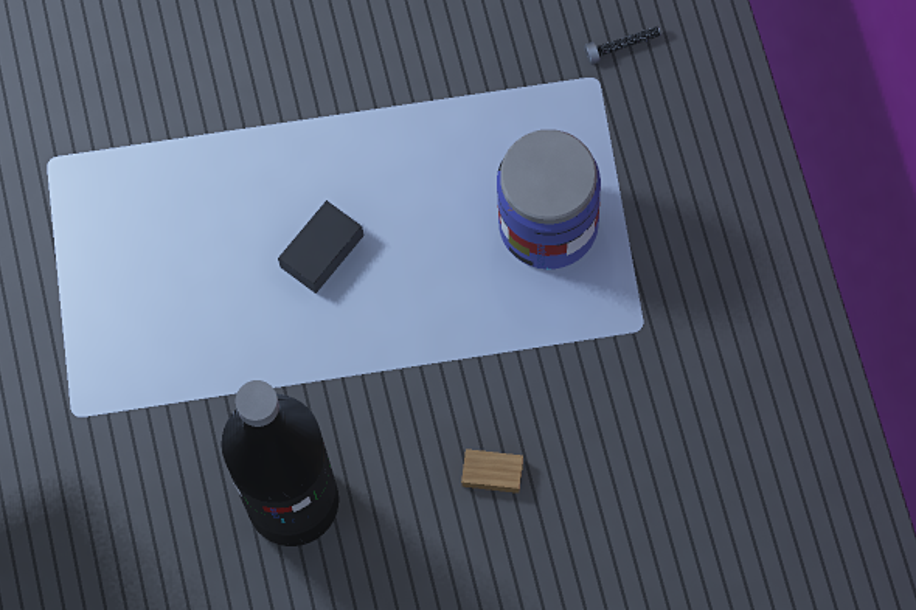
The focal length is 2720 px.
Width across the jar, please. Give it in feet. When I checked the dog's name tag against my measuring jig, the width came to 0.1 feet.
0.3 feet
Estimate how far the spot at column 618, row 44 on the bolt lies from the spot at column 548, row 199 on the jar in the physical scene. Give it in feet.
0.7 feet
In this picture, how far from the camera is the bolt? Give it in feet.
7.8 feet
